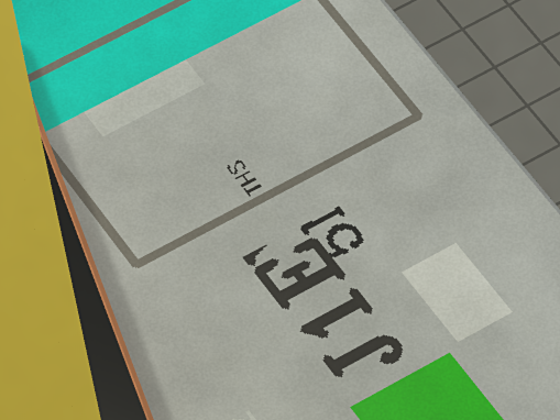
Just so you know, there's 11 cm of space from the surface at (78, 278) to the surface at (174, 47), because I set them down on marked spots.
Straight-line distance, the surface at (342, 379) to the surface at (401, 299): 4 cm.
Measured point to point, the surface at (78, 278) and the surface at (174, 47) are 11 cm apart.
